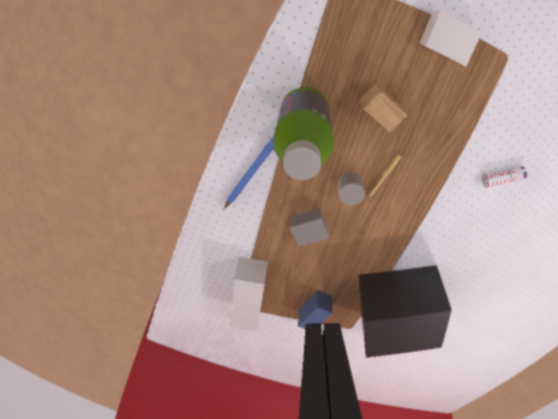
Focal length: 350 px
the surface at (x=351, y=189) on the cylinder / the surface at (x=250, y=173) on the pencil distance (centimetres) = 12.4
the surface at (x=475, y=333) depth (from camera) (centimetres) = 61.3
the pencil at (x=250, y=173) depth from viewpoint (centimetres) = 42.6
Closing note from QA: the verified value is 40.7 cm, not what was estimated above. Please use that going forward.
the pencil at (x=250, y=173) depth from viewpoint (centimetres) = 40.7
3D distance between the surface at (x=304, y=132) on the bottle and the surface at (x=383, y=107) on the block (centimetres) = 10.7
